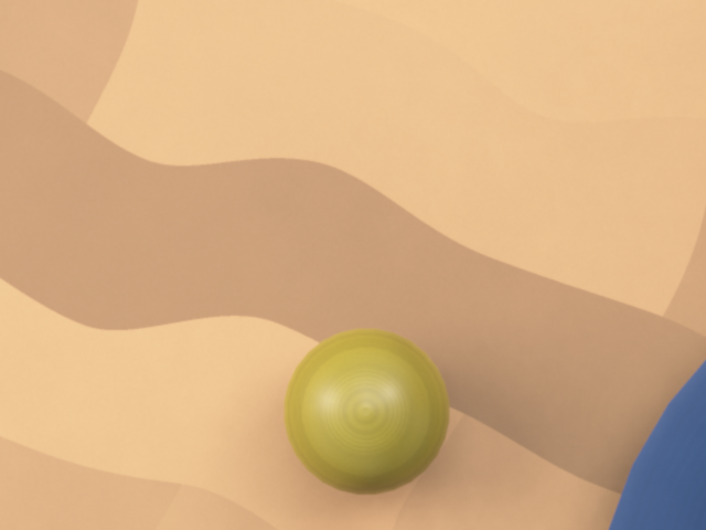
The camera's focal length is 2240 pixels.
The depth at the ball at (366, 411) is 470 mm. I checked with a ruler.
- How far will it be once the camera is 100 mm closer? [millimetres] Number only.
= 370
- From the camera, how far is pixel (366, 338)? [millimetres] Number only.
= 480
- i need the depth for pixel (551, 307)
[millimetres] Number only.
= 507
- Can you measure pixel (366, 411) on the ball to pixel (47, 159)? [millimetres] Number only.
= 100
